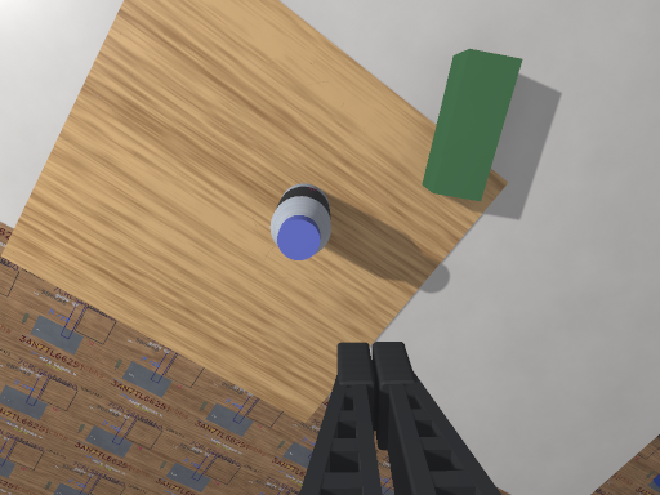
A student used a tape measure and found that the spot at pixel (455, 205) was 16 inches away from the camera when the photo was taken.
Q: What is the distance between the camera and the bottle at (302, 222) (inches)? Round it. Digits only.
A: 12
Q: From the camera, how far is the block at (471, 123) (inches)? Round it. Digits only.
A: 13
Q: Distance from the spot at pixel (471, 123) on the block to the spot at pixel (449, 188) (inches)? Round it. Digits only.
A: 2
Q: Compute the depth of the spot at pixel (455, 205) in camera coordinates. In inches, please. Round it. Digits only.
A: 16
